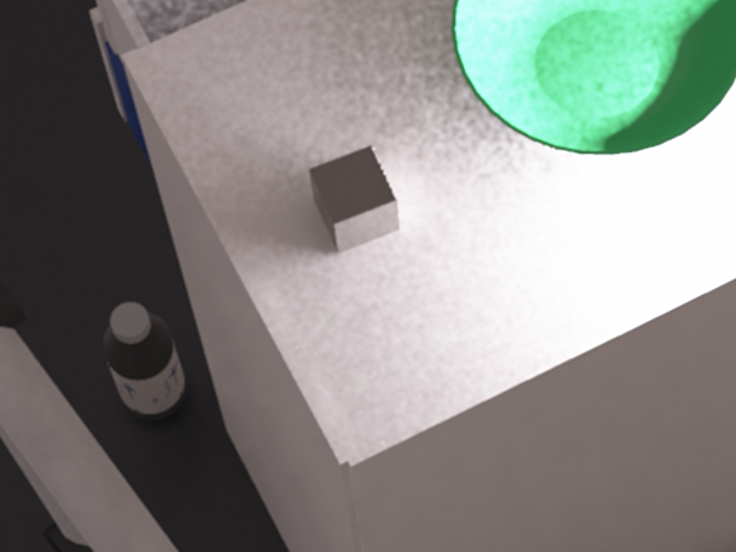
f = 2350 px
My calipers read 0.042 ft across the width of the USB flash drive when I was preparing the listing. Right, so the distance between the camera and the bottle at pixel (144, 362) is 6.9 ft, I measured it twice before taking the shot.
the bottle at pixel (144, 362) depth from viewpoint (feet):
6.9
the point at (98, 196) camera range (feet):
7.6
